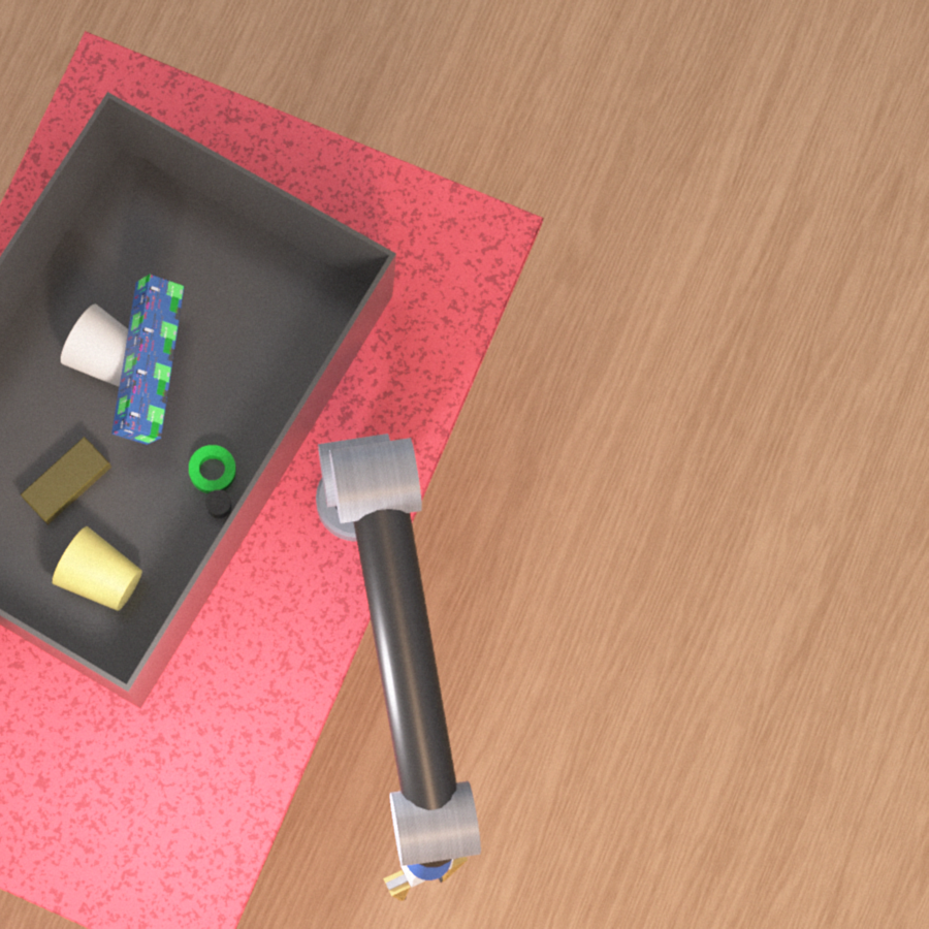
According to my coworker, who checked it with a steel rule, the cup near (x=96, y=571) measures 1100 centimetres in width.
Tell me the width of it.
1100 centimetres can't be right. It looks like about 9 centimetres.
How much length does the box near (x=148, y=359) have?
20 centimetres
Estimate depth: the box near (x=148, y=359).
266 centimetres
